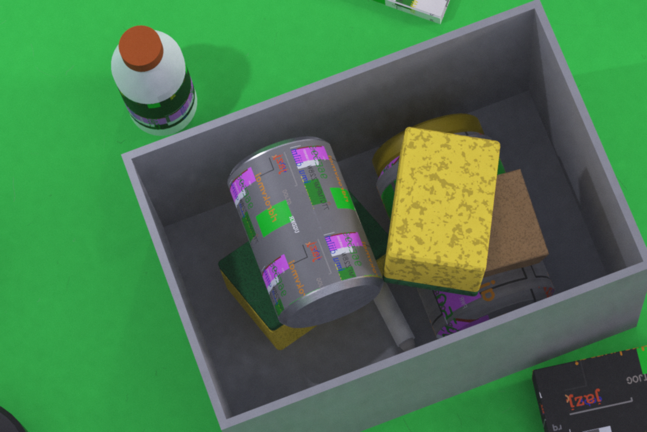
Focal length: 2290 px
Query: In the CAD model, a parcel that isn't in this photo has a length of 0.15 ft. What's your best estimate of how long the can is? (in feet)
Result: Approx. 0.4 ft
